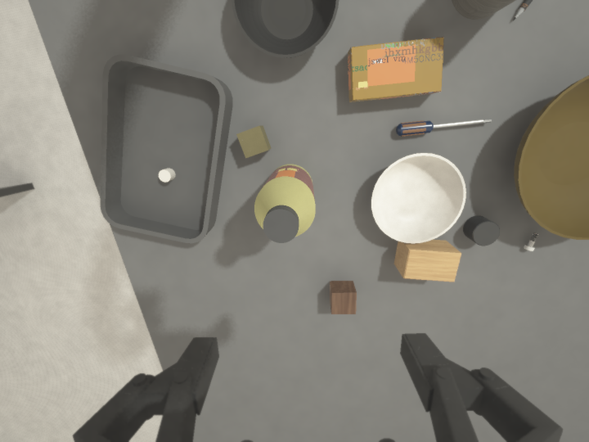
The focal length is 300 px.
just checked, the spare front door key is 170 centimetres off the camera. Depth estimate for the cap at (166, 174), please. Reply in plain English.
The cap at (166, 174) is at a depth of 39.3 centimetres.

